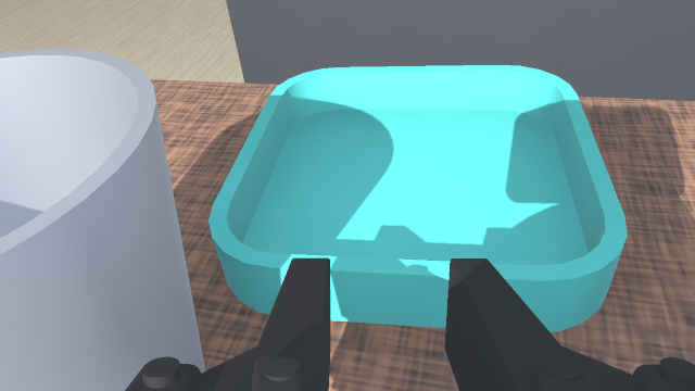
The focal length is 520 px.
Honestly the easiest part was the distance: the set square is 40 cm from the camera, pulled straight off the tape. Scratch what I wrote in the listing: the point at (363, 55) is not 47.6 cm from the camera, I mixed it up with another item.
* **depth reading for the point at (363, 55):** 48.9 cm
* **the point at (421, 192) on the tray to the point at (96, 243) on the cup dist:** 12.2 cm
